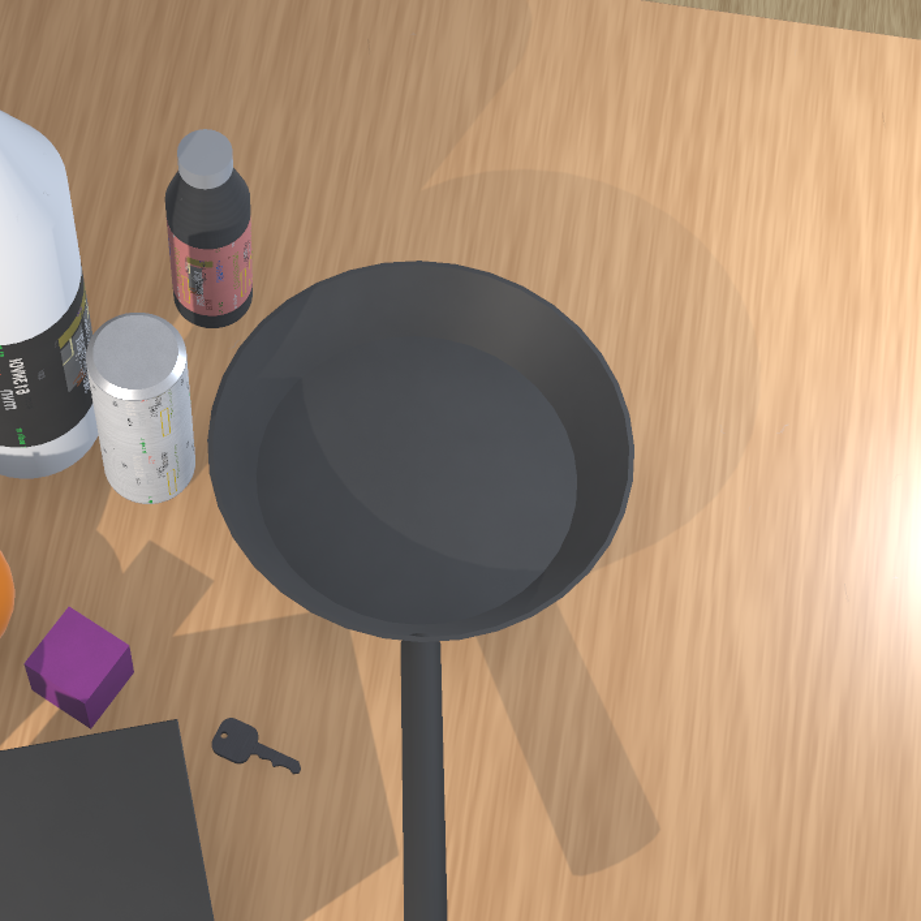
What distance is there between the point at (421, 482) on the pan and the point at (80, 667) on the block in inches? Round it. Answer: 9
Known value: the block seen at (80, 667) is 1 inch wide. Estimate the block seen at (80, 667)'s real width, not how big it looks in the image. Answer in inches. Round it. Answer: 1
